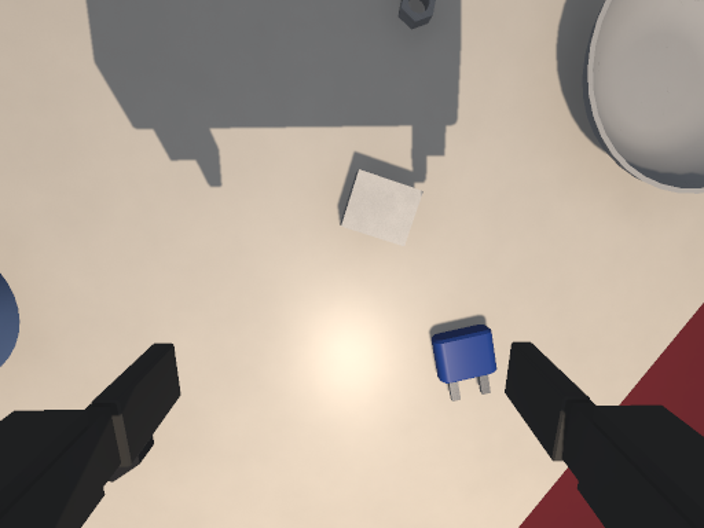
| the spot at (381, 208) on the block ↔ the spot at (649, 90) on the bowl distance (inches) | 8 |
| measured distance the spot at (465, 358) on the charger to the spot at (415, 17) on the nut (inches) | 8 |
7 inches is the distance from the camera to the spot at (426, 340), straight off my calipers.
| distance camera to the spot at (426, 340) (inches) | 7 |
